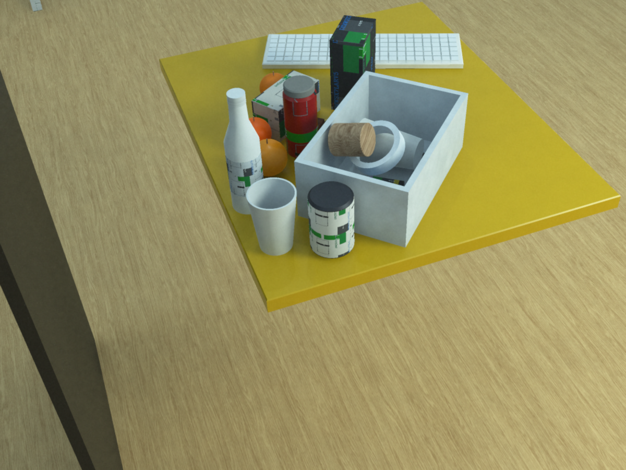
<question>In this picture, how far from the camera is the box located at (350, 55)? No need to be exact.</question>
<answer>~1.5 metres.</answer>
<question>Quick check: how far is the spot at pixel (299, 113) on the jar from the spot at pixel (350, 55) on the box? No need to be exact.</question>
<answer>~0.2 metres.</answer>
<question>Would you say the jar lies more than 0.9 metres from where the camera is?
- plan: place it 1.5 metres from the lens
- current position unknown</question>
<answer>Yes.</answer>
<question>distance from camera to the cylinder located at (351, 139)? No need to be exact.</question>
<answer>~1.4 metres.</answer>
